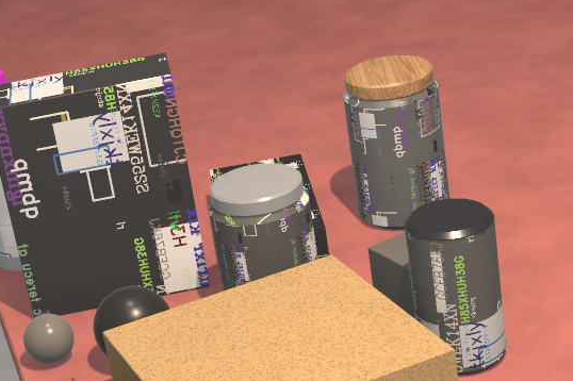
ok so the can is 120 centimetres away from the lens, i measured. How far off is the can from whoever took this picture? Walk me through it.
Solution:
Distance = 120.0 cm (as stated)
There's nothing to calculate: the depth is 120.0 cm.
